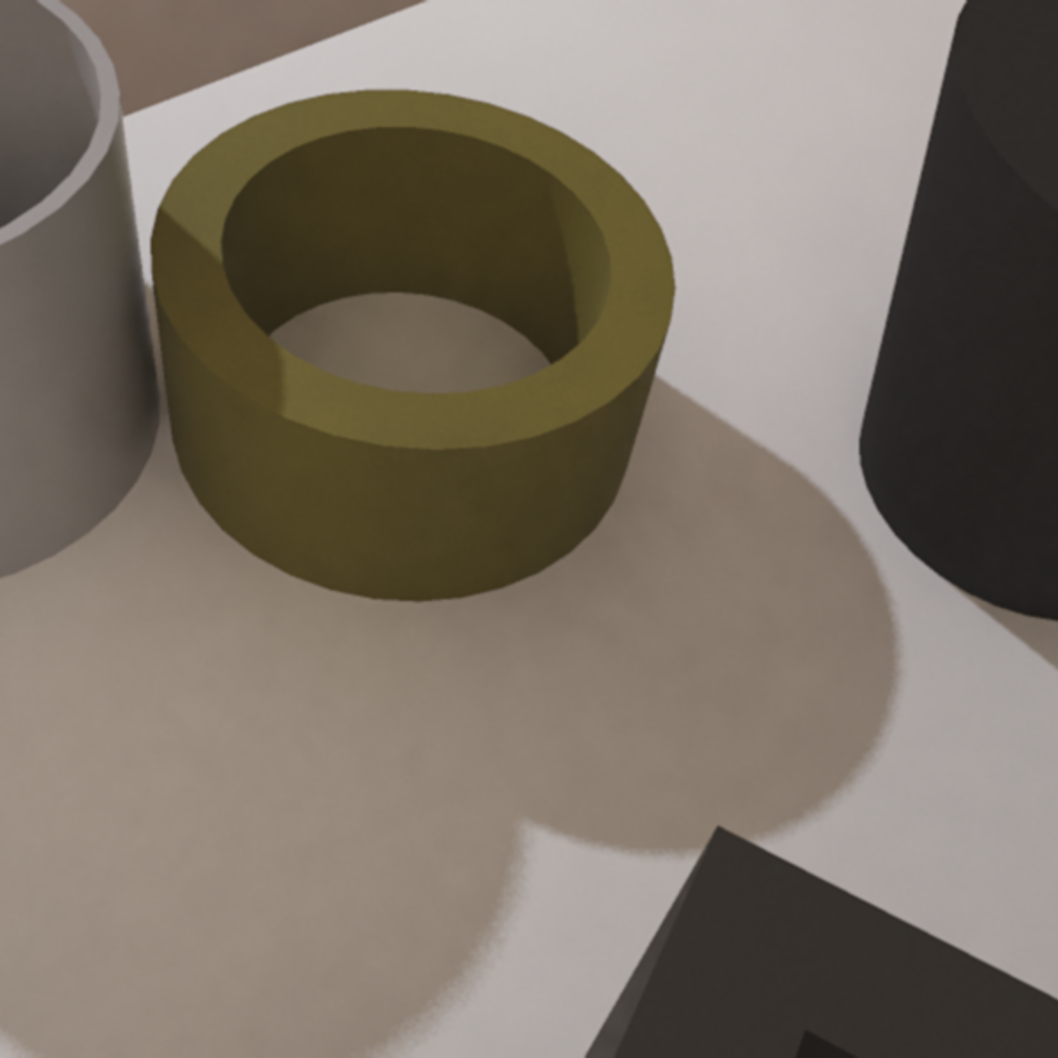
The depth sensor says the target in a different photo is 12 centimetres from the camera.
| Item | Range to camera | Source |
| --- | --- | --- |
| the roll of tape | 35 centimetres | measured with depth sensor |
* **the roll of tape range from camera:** 35 centimetres.
